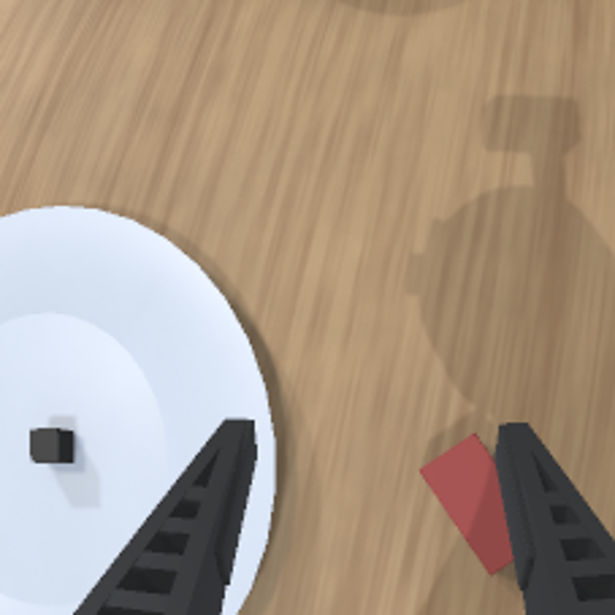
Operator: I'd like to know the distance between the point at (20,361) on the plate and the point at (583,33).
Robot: Looks like 36 centimeters.
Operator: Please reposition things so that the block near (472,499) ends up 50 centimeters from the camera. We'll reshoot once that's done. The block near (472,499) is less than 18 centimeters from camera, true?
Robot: nope
